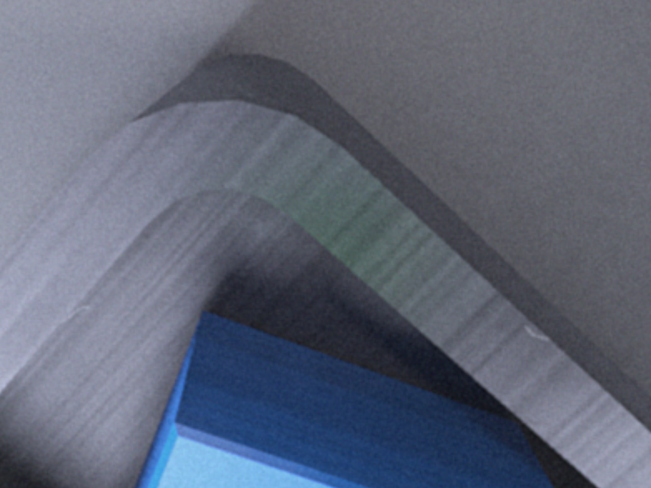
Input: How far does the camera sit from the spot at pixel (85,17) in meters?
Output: 0.134
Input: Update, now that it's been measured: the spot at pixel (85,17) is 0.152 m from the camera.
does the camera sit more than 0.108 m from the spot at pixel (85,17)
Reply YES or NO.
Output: YES
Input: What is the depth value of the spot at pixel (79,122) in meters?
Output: 0.157
